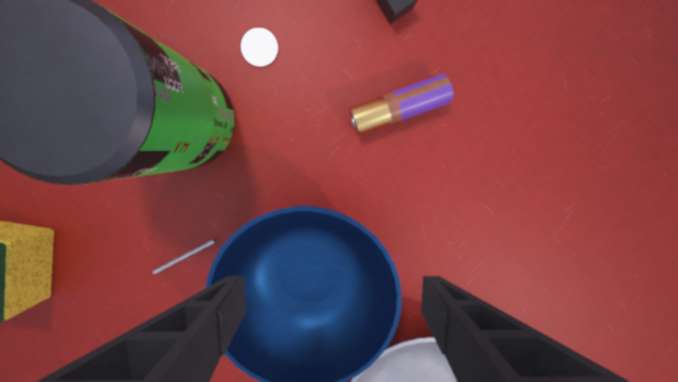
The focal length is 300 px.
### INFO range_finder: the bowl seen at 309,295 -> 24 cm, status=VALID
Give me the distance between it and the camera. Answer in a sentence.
The bowl seen at 309,295 sits 24 cm from the camera.

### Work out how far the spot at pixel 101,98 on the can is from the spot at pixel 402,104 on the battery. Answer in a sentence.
Going straight from the spot at pixel 101,98 on the can to the spot at pixel 402,104 on the battery covers 16.3 cm.

